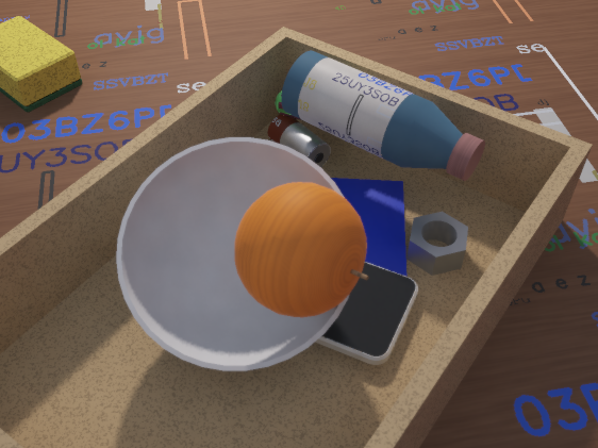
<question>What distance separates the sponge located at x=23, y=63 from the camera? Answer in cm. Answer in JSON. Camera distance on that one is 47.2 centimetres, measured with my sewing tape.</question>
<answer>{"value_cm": 47.2}</answer>
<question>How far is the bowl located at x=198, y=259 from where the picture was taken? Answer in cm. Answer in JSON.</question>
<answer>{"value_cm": 35.6}</answer>
